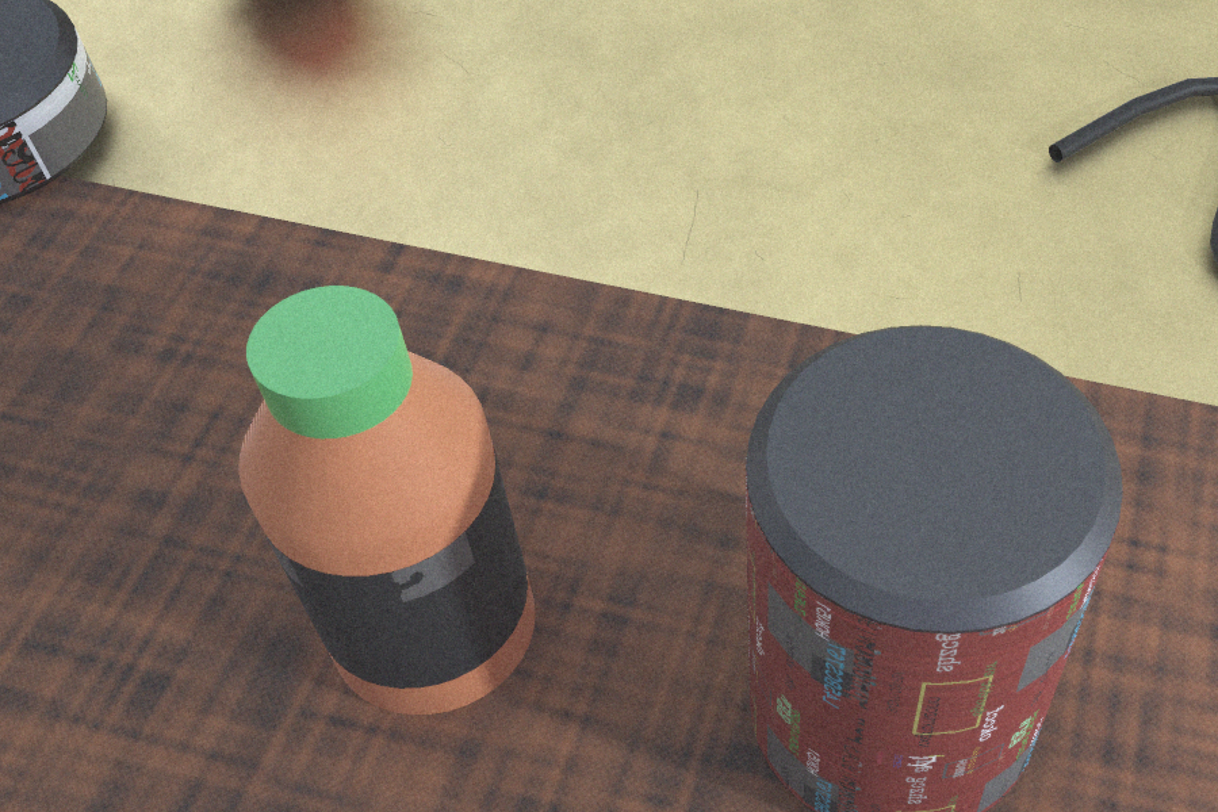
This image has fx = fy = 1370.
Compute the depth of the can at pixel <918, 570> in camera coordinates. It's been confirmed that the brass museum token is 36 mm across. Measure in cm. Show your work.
True size ≈ 7.0 cm
Opposite edges: (746, 517), (1073, 640)
Apparent size = √((1073 − 746)² + (640 − 517)²) = 349 px
Depth = focal length × true size / apparent size = 1370 × 7.0 / 349 = 27.5 cm
